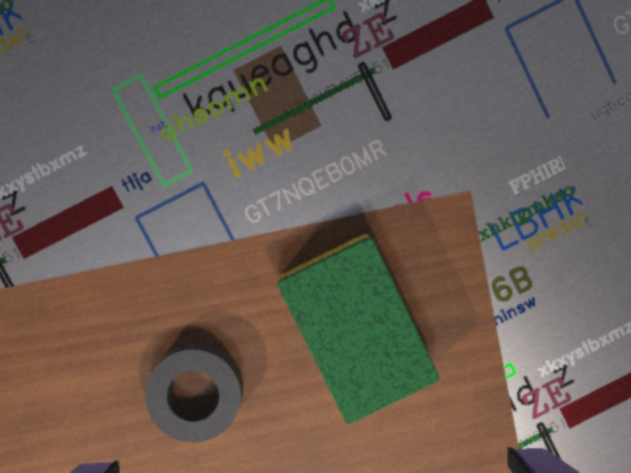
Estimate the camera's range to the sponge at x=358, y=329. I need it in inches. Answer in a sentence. That's 15.6 inches.
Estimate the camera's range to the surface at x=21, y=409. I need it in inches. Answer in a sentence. The surface at x=21, y=409 sits about 16.8 inches away.
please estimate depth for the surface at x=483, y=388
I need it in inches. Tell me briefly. Roughly 17 inches.
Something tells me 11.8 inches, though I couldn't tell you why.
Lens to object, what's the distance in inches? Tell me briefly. Depth: 17 inches.
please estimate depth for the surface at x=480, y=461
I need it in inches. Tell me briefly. Maybe 17.1 inches.
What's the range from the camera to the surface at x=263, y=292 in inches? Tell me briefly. Around 16.7 inches.
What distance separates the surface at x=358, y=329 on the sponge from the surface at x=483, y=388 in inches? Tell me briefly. Around 3.9 inches.
